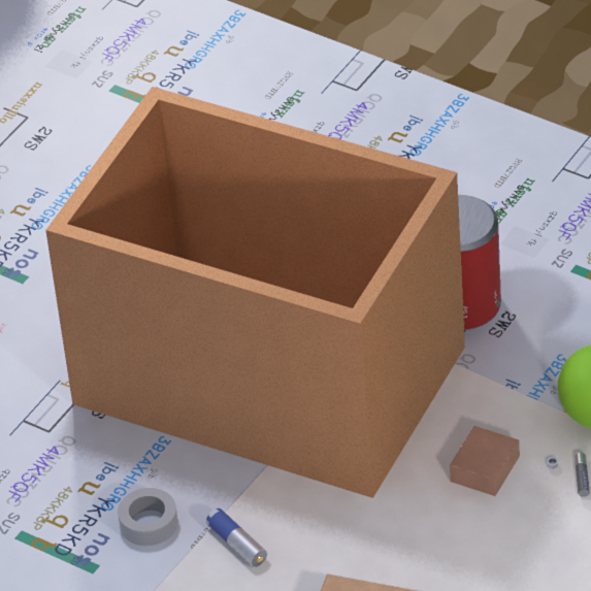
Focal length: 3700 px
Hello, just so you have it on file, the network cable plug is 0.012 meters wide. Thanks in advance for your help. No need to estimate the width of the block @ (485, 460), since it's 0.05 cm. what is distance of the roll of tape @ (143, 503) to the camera It's roughly 3.25 meters from the lens.
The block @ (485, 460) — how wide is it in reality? About 0.05 meters, going by the photo. Is 0.05 cm a typo?
